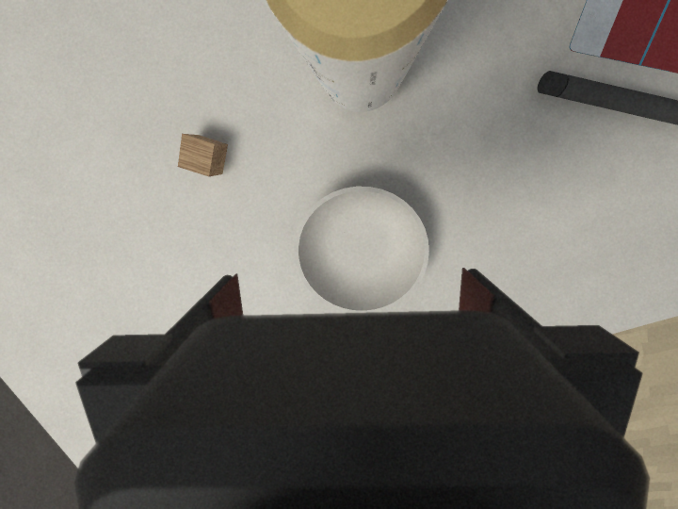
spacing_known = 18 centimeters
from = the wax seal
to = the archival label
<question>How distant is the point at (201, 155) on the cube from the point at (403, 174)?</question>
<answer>13.3 centimeters</answer>
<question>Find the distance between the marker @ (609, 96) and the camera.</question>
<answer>18.4 centimeters</answer>
